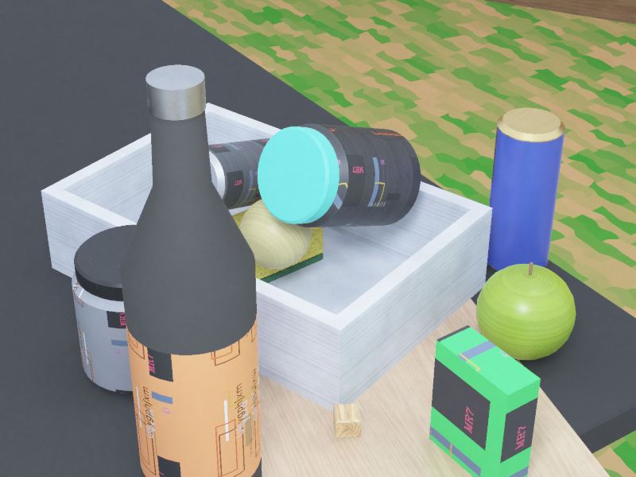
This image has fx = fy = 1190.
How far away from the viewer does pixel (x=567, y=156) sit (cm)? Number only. 304.7
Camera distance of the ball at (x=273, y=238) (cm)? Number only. 90.4
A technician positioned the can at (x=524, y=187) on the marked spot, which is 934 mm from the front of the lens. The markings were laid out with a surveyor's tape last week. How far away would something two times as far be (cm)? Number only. 186.8
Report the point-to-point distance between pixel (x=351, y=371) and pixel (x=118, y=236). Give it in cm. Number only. 19.3
